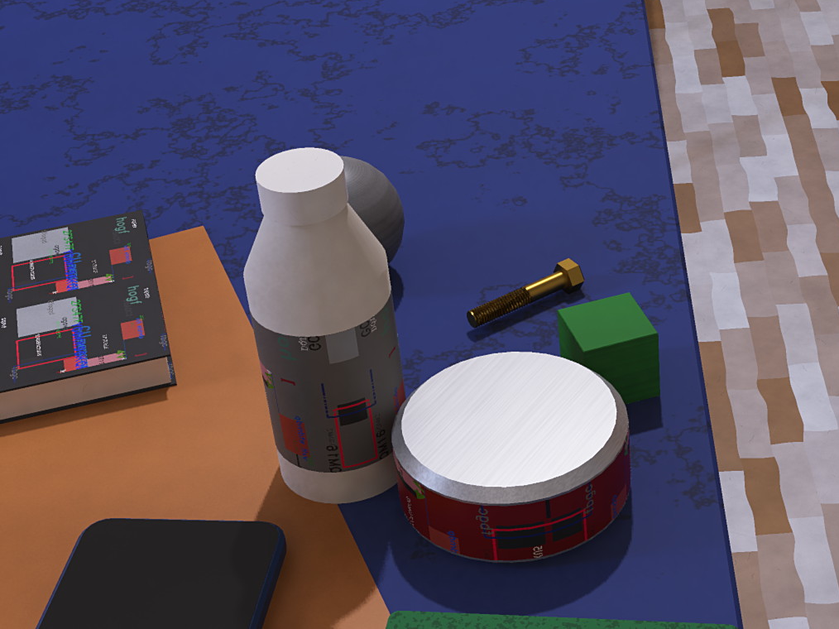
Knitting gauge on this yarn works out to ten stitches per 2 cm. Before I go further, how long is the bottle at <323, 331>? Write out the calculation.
Distance from the camera ≈ 61.0 cm
Endpoints: (293, 149), (358, 501)
Span in pixels = sqrt((358 - 293)^2 + (501 - 149)^2) = 358 px
Focal length ≈ 1710 px
True span = distance from the camera * span in pixels / focal length = 61.0 * 358 / 1710 = 12.8 cm
